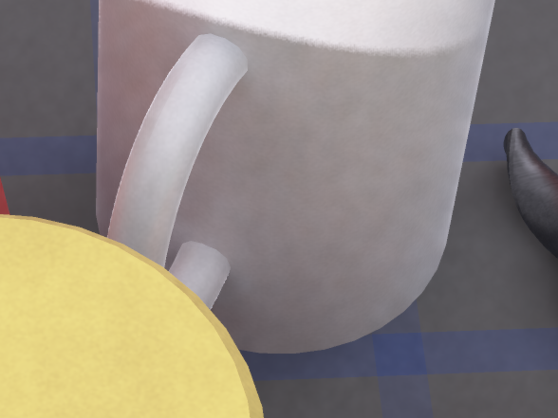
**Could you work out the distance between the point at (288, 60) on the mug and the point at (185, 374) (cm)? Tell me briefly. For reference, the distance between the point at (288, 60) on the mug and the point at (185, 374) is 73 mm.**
Using the given value, 7.3 centimeters.

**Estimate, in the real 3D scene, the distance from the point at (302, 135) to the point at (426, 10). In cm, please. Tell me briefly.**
2.5 centimeters

